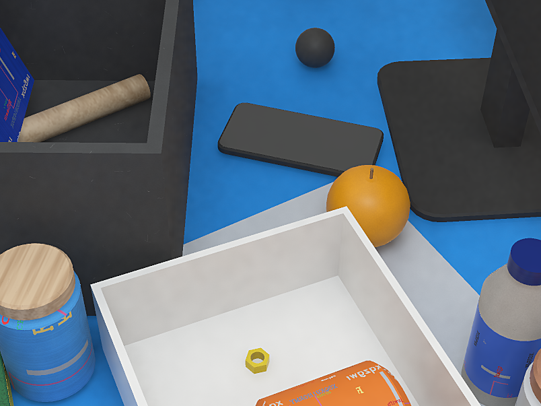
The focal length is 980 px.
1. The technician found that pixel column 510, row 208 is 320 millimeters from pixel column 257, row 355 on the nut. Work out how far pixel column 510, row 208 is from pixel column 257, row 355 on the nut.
320 millimeters
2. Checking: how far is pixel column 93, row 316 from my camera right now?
926 millimeters
